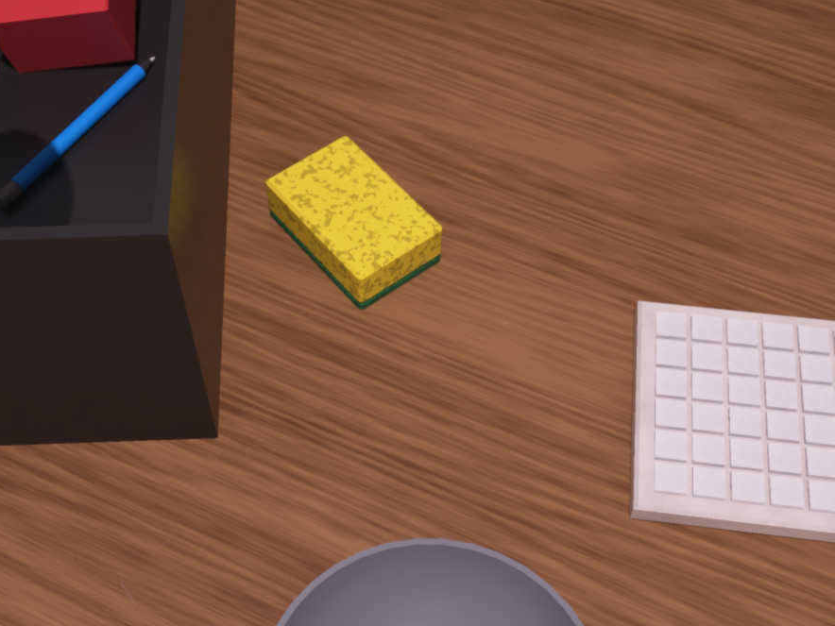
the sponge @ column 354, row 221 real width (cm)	6.5
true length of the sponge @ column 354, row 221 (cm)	9.6
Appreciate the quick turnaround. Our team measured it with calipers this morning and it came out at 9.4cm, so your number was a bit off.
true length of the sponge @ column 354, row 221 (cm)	9.4
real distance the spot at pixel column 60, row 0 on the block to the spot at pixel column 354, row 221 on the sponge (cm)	23.2
